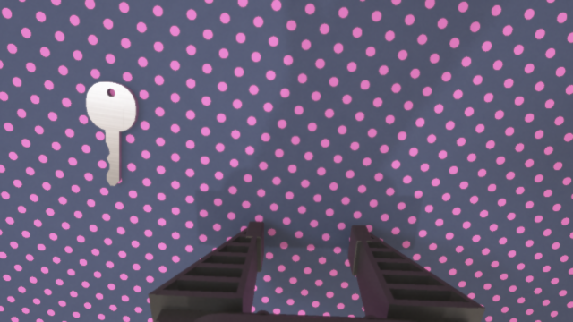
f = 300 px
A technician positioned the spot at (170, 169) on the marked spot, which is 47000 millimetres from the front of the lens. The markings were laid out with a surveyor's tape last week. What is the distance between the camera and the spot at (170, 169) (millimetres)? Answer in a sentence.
47000 millimetres can't be right. It looks like about 148 millimetres.
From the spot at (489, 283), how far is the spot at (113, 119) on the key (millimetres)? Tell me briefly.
Close to 214 millimetres.
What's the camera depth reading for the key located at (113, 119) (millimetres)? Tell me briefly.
Looks like 138 millimetres.
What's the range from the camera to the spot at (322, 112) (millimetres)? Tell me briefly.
Maybe 140 millimetres.
